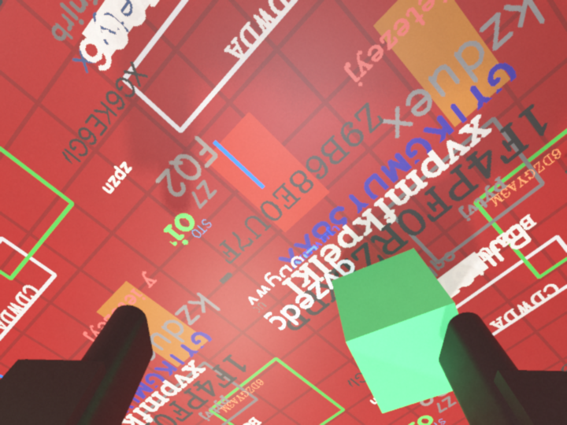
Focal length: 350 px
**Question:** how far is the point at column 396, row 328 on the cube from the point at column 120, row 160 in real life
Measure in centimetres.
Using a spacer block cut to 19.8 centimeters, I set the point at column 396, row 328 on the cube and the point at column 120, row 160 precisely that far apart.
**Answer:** The distance from the point at column 396, row 328 on the cube to the point at column 120, row 160 is 19.8 centimeters.

